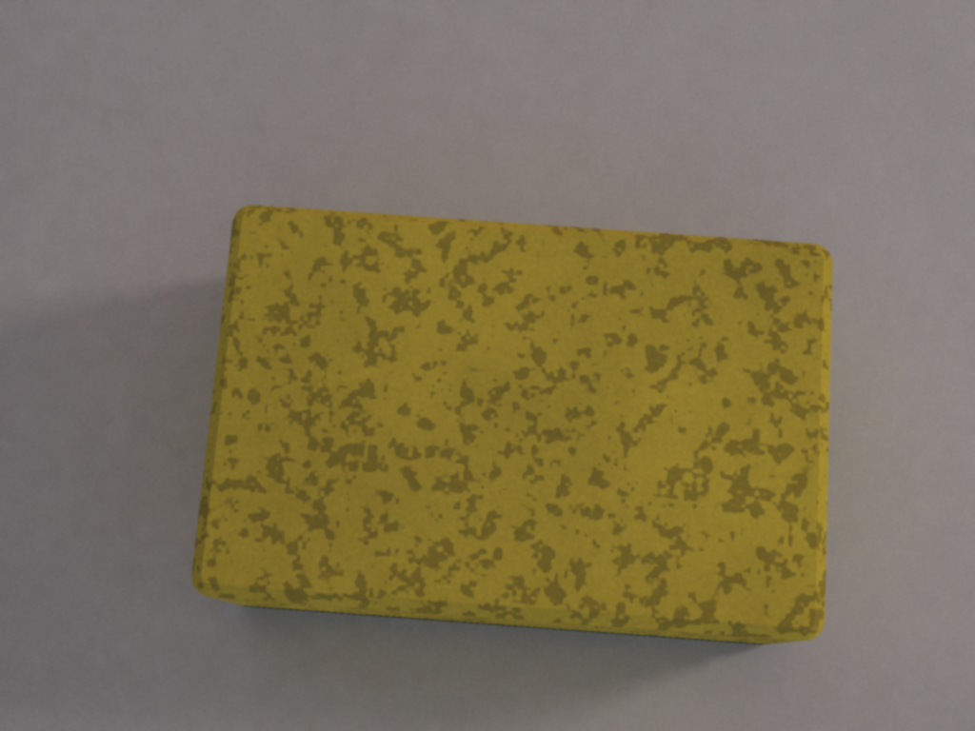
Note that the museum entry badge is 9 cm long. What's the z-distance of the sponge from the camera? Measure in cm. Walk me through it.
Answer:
True size ≈ 10.3 cm
Edge pixels: (212, 404), (827, 446)
Size in pixels = sqrt((827 - 212)^2 + (446 - 404)^2) = 616 px
Focal length ≈ 1420 px
Depth = focal length * true size / size in pixels = 1420 * 10.3 / 616 = 23.7 cm
